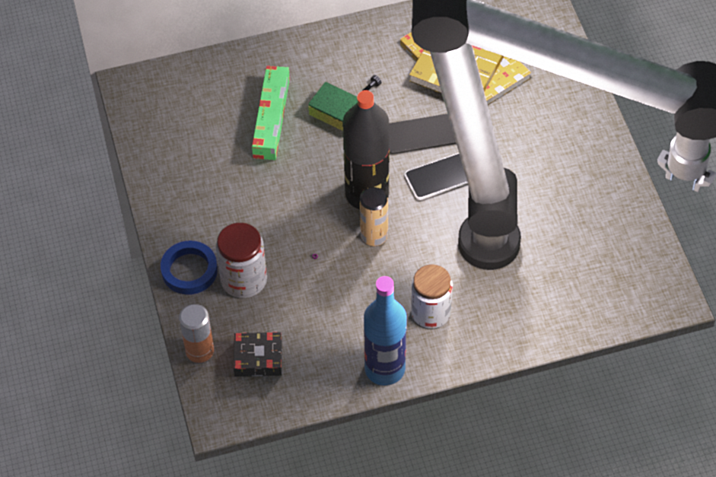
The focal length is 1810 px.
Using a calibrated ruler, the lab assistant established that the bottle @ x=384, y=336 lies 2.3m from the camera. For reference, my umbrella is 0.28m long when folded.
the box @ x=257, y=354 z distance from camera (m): 2.41
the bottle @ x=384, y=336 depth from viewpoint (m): 2.3
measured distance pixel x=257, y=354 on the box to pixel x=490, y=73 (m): 0.57
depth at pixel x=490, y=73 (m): 2.65
